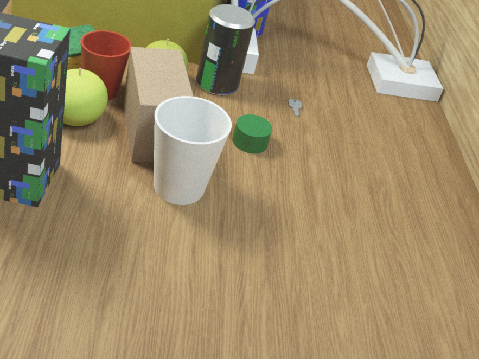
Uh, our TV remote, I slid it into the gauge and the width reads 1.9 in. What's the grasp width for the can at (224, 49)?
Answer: 2.5 in.
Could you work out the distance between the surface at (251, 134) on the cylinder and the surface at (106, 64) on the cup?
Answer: 8.3 in.
